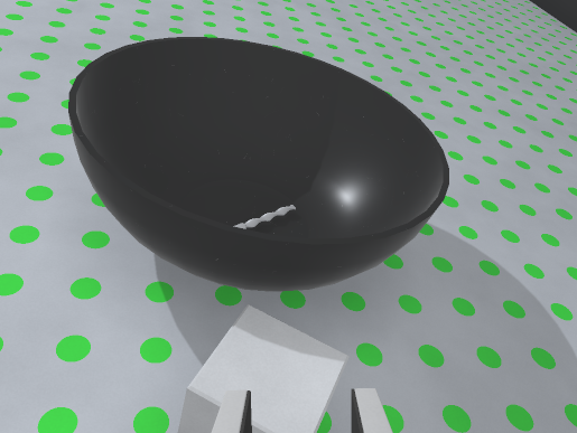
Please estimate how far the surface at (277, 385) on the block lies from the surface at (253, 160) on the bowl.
185 mm
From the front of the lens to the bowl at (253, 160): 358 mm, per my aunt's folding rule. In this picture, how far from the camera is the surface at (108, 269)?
268 mm
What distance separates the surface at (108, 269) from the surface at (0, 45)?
261 mm
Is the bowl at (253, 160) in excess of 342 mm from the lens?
yes
